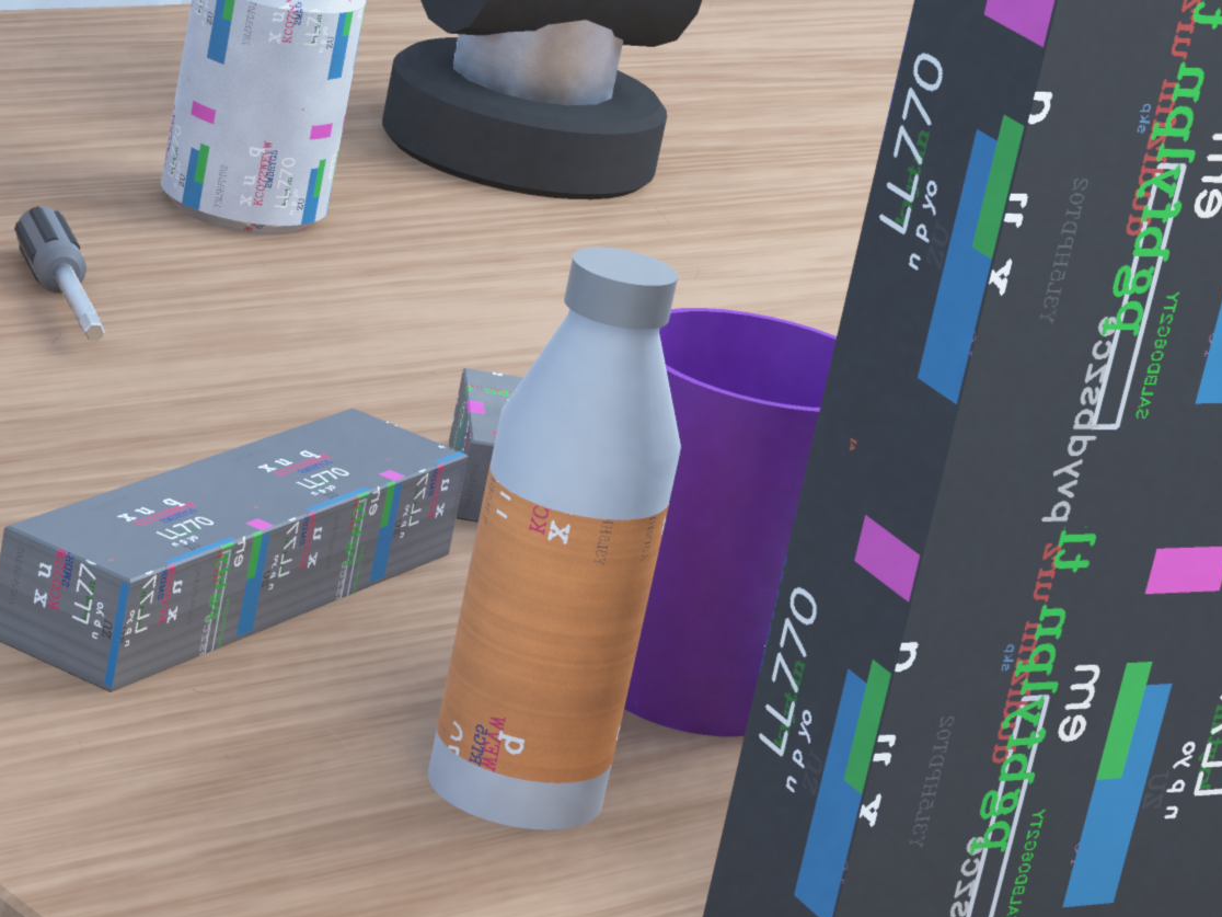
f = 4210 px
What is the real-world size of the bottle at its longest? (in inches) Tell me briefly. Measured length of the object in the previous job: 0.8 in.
Approximately 6.6 in.
